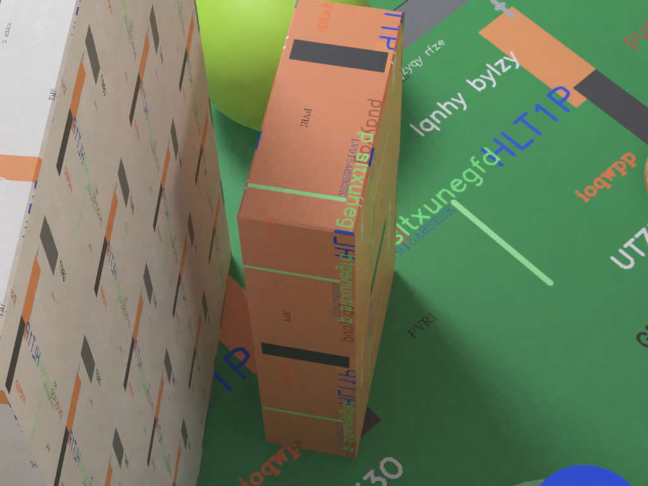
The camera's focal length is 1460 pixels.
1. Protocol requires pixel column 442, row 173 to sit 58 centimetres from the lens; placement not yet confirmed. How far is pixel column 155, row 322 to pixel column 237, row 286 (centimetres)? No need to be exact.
16
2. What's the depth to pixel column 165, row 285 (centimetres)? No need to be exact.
47
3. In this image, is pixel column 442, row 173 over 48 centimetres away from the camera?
yes
